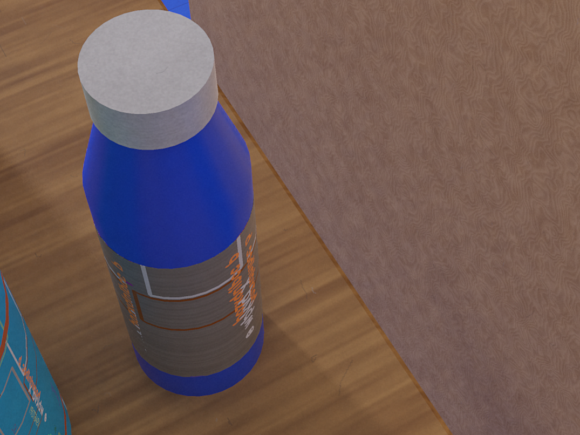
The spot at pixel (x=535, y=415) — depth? Around 0.901 metres.
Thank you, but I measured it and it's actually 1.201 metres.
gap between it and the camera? 1.201 metres.
